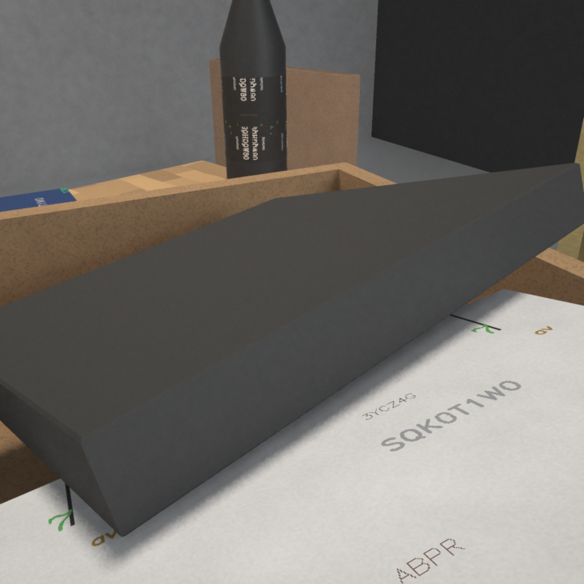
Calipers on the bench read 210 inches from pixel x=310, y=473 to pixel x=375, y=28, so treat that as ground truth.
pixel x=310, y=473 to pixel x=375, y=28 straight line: 210 inches
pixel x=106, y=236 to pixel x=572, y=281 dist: 11.1 inches
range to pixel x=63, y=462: 5.8 inches
